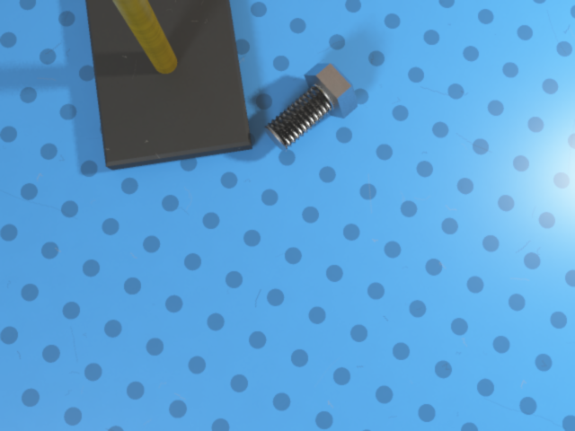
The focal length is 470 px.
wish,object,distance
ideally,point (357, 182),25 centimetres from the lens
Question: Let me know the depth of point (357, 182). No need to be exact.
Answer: around 29 centimetres

